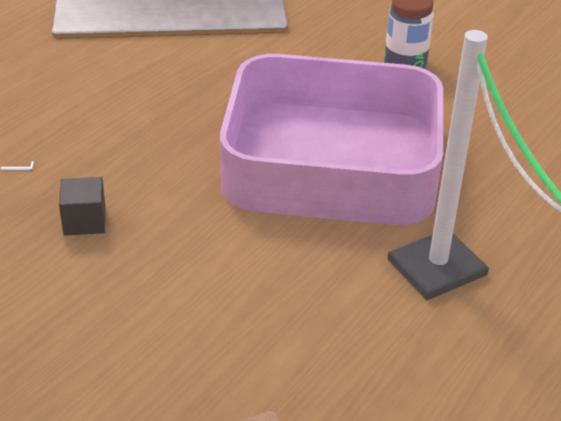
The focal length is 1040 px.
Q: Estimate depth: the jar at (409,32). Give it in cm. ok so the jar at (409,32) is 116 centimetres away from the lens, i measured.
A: 116 centimetres
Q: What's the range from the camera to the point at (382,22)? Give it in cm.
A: about 129 centimetres
